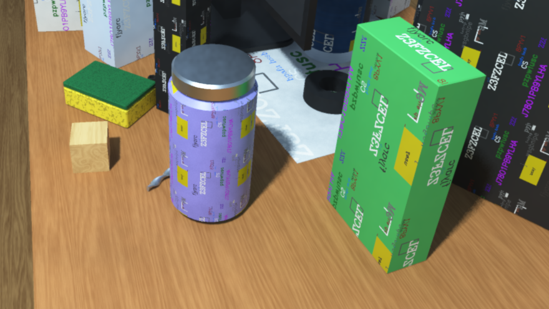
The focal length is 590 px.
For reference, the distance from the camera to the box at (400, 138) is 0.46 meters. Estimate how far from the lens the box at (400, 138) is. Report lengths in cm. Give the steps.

Depth = 46.0 cm (given)
No estimate is needed, so the answer is 46.0 cm.
